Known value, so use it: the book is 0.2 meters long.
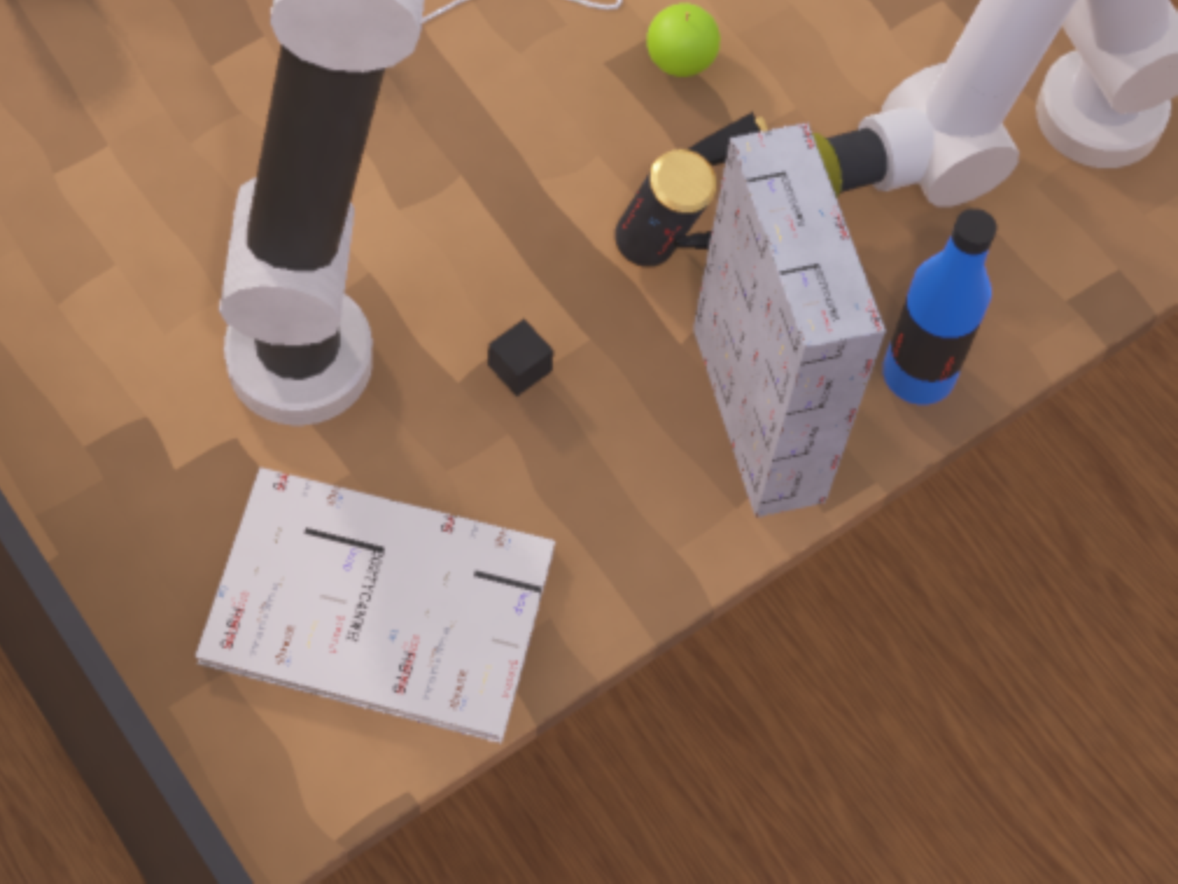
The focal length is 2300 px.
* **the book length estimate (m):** 0.2
